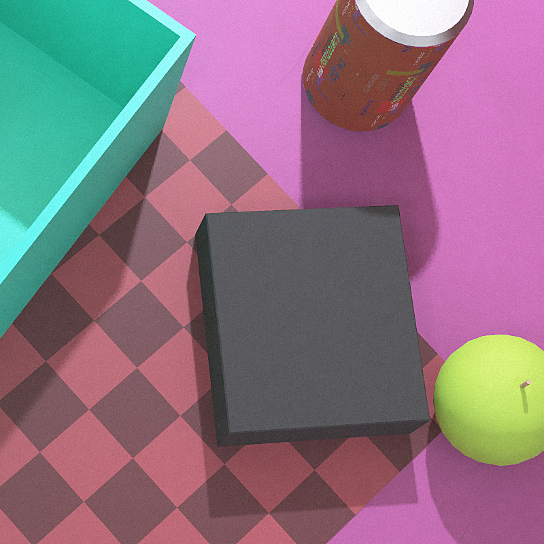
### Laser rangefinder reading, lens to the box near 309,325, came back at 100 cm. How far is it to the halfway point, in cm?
50

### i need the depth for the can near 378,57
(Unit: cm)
98.5

